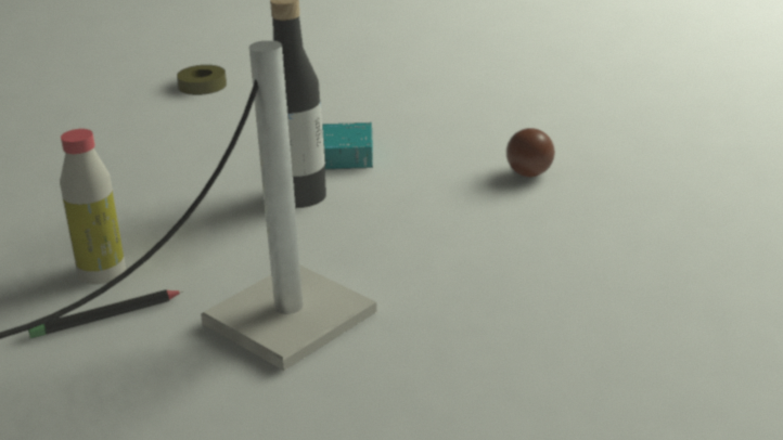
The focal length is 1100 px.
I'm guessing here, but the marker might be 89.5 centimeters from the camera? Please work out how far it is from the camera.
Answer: Around 103.6 centimeters.
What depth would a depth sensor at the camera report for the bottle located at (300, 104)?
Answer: Around 117 centimeters.
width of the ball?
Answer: Around 5.5 centimeters.
